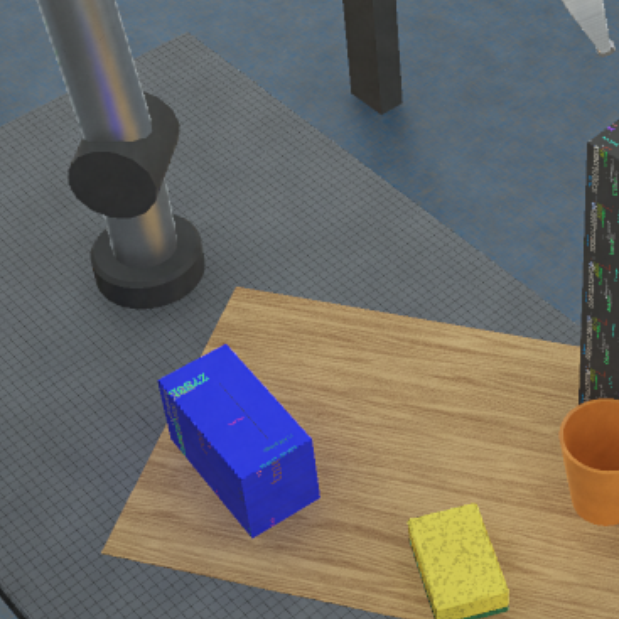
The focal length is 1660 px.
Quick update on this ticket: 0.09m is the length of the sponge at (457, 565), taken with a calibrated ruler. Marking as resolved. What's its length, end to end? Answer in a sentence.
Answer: Along its longest axis, the sponge at (457, 565) measures 0.09m.
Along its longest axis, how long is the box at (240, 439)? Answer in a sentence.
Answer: Along its longest axis, the box at (240, 439) measures 0.15m.
